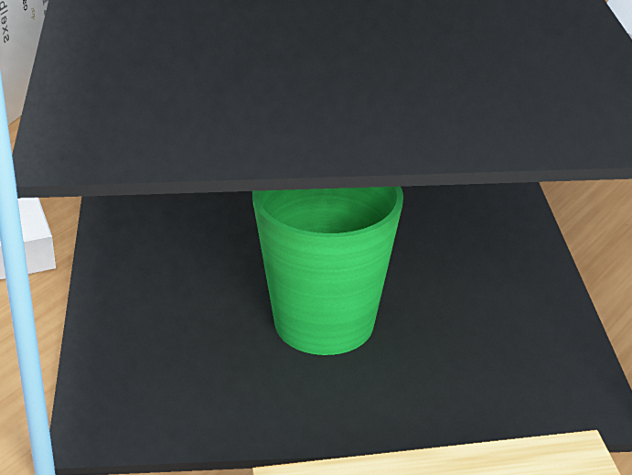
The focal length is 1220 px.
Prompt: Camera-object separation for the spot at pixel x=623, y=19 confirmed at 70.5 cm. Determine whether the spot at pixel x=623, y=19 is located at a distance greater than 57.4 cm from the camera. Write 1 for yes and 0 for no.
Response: 1

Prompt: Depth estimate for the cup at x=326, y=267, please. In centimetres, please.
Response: About 50.6 cm.

